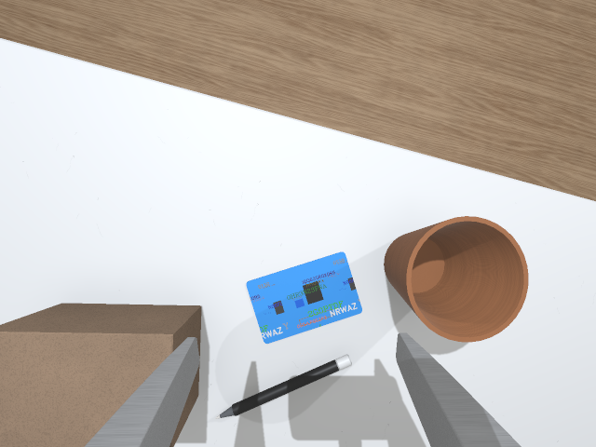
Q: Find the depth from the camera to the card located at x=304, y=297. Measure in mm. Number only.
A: 263
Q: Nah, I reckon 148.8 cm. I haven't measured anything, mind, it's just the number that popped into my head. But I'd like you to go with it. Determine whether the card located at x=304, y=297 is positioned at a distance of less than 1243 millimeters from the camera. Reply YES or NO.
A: YES
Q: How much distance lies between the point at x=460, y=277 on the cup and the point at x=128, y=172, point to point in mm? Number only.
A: 276
